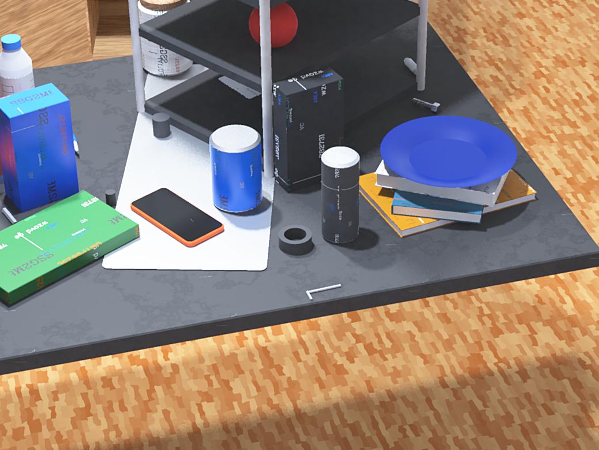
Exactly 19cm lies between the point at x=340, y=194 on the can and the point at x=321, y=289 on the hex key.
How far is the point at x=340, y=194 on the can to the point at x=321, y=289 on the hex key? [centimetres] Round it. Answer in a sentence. Between the point at x=340, y=194 on the can and the point at x=321, y=289 on the hex key, the distance is 19cm.
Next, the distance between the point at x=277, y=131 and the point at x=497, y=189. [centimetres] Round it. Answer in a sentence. The segment joining the point at x=277, y=131 and the point at x=497, y=189 has a length of 45cm.
